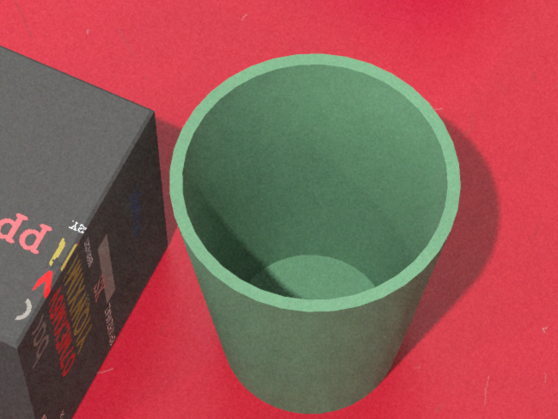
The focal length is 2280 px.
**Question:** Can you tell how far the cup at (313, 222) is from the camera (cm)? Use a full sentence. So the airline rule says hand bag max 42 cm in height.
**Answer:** In camera coordinates, the cup at (313, 222) has a depth of 60.2 centimetres.

